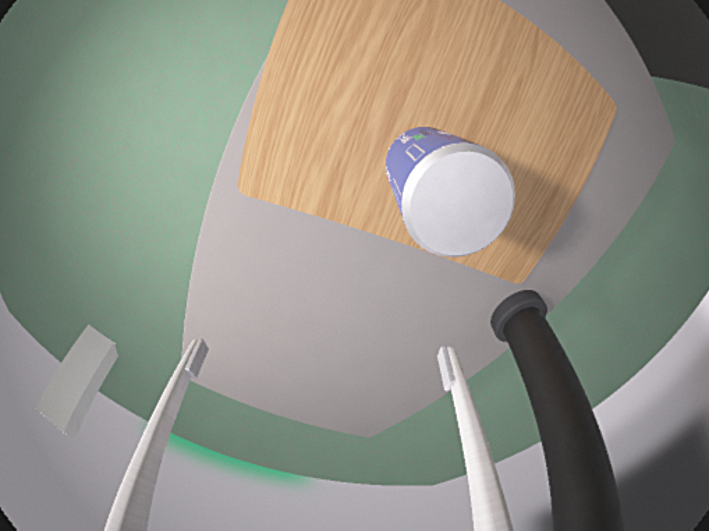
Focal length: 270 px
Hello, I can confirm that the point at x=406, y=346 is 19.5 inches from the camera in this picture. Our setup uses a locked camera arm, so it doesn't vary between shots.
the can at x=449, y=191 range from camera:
7 inches
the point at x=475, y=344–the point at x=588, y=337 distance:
92.6 inches
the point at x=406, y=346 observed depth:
19.5 inches
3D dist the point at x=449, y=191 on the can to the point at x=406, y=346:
15 inches
